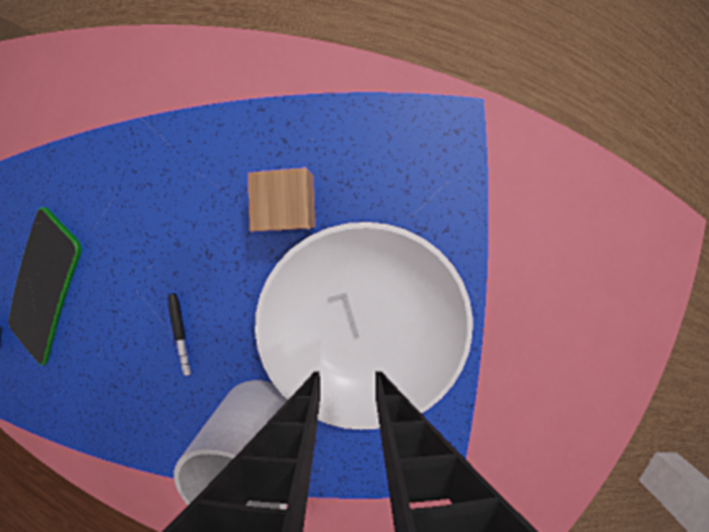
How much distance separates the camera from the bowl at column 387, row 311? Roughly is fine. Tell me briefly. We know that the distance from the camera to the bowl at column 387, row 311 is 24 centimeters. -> Based on your figure, 24 centimeters.
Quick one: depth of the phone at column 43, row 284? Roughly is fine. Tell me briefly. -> It's 24 centimeters away.
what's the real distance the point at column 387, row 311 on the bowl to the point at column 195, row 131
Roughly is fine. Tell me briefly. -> 19 centimeters
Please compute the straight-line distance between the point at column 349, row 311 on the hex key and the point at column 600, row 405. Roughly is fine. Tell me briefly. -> 25 centimeters
